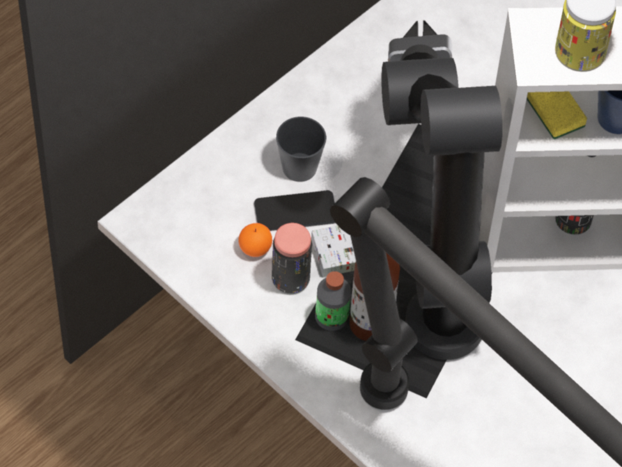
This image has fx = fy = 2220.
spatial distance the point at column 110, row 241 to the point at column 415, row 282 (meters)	0.7
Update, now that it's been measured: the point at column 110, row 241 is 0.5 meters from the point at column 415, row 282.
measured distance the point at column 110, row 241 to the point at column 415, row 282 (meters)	0.5
